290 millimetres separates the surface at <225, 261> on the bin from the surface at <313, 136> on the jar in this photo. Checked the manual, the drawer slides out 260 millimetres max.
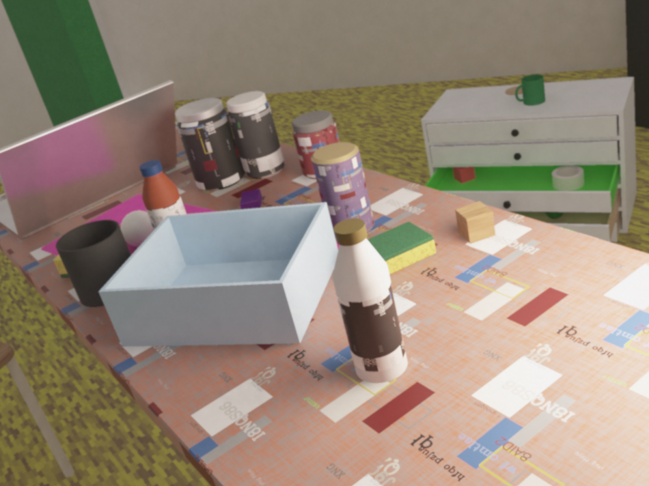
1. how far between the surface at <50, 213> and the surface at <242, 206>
around 385 millimetres
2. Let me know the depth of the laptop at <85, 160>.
around 1313 millimetres
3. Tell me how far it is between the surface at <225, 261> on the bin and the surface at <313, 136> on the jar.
290 millimetres
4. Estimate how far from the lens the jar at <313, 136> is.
around 1231 millimetres
